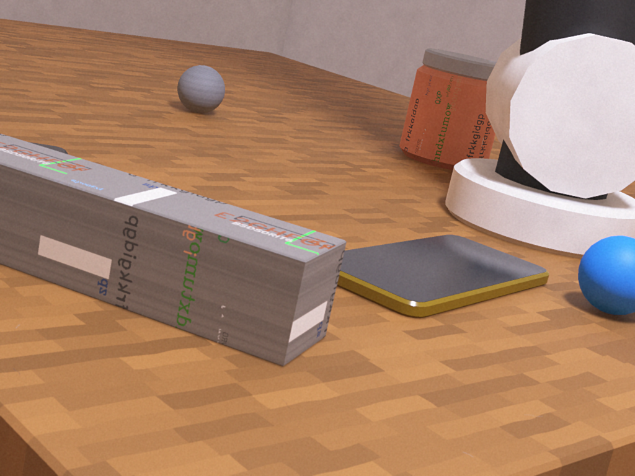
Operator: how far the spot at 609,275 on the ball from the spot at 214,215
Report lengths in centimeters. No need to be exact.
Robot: 23 cm.
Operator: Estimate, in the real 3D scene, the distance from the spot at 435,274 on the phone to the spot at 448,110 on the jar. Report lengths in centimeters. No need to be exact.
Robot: 37 cm.
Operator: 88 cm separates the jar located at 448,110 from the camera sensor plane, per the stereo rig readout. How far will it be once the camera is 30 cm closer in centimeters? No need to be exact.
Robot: 58 cm.
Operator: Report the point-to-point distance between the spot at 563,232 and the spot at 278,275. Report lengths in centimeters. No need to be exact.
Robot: 33 cm.
